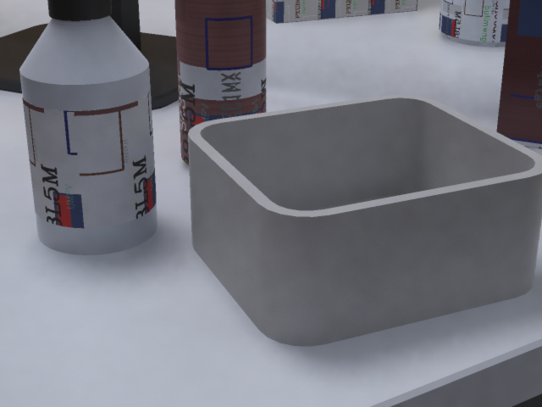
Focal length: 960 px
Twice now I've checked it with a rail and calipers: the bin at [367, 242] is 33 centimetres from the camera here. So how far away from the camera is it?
33 centimetres
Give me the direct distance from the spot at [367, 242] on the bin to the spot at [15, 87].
~34.8 centimetres
